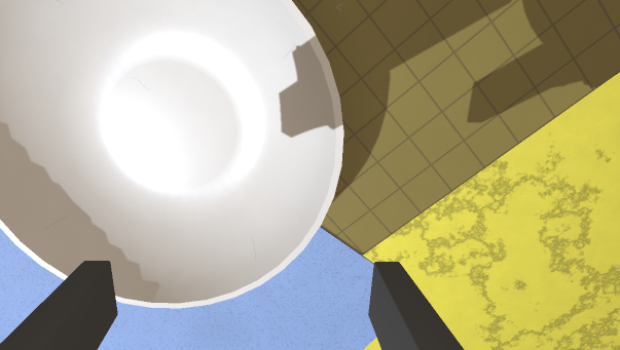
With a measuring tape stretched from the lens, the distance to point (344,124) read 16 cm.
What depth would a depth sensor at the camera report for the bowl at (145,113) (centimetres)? That's 14.8 cm.
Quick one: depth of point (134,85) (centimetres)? The camera is 14.4 cm from point (134,85).
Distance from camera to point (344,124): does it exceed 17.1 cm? no
